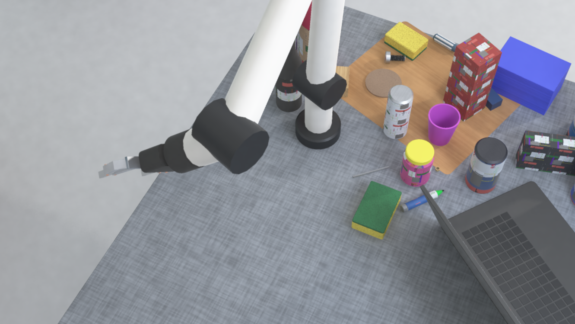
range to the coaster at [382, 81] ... 1.87 m
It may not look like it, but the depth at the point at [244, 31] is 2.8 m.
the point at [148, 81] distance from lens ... 2.68 m
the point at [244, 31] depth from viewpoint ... 2.8 m
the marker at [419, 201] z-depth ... 1.67 m
